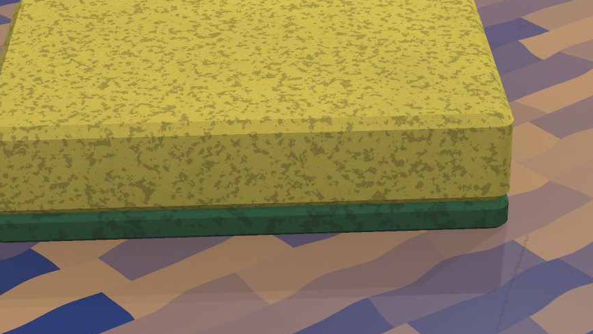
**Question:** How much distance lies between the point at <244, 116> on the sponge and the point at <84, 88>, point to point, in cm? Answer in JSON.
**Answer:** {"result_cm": 3.5}

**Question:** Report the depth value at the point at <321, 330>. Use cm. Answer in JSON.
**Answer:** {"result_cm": 28.4}

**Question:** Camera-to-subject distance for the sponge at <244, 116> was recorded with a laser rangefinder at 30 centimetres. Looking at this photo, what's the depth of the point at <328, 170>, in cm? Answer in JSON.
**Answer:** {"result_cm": 30.2}

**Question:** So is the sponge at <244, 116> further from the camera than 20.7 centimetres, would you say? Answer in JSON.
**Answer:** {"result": true}

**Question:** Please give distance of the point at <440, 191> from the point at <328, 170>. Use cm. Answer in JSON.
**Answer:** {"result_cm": 2.2}

